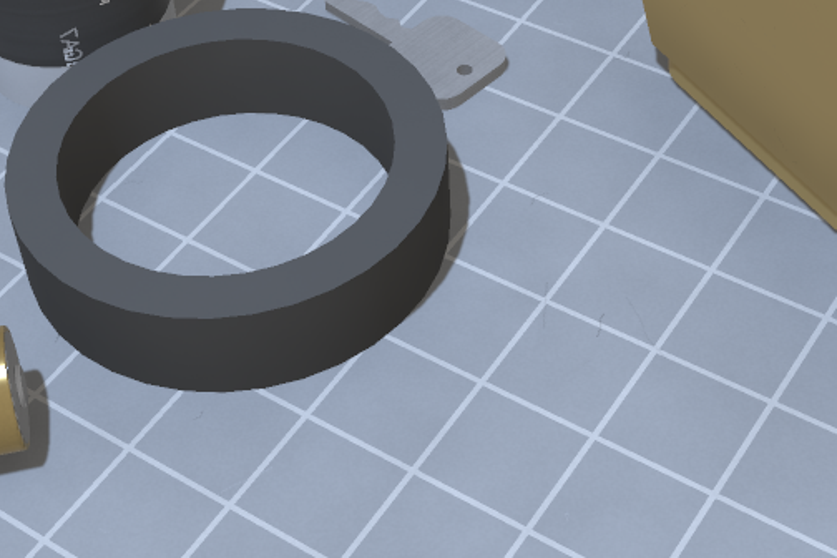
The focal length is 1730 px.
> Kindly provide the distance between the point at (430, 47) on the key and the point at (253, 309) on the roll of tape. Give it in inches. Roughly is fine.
4
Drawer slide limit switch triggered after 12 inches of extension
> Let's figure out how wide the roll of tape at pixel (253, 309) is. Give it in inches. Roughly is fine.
4
